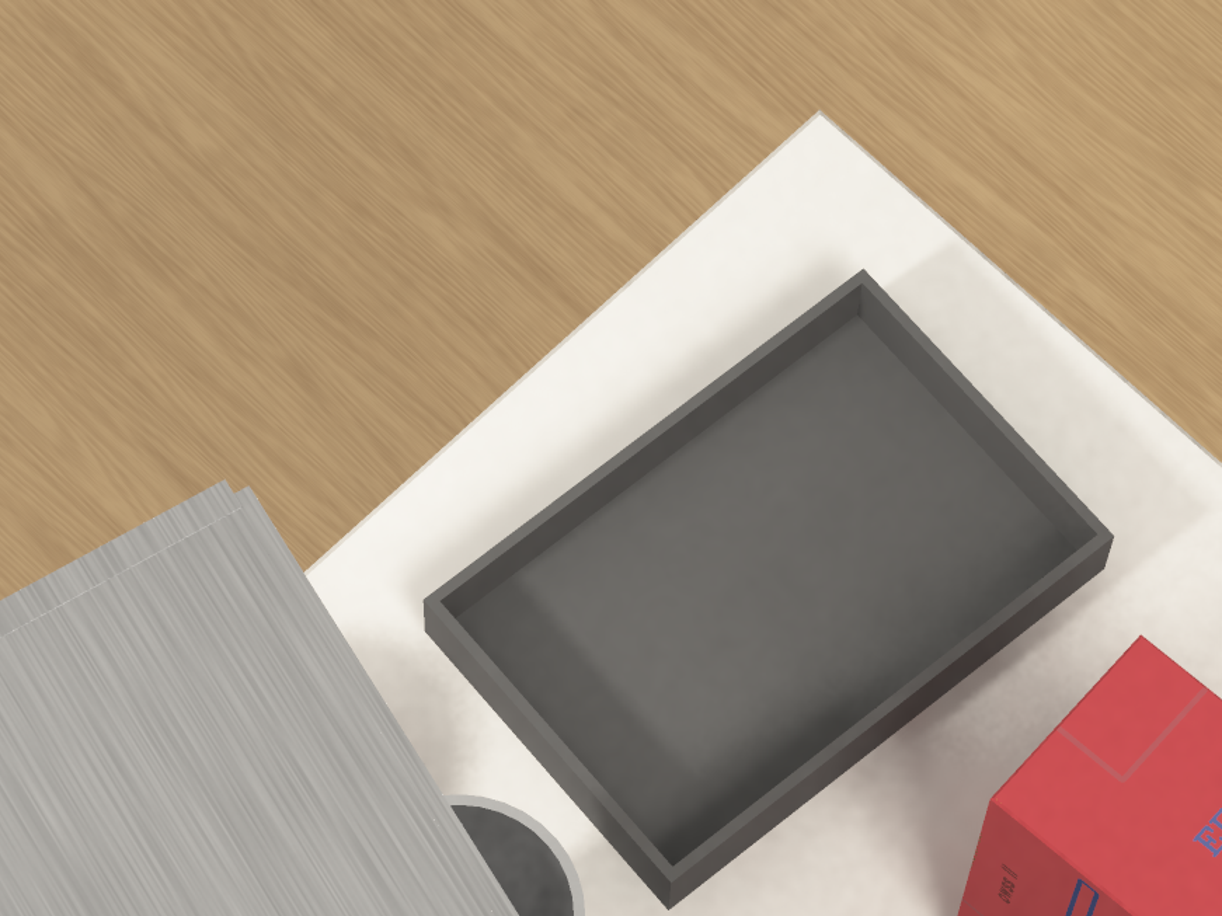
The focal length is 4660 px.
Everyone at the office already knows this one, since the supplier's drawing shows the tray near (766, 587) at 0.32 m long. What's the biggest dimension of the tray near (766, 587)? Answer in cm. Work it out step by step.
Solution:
True span = 32.0 cm (your figure)
There's nothing to calculate: the length is 32.0 cm.
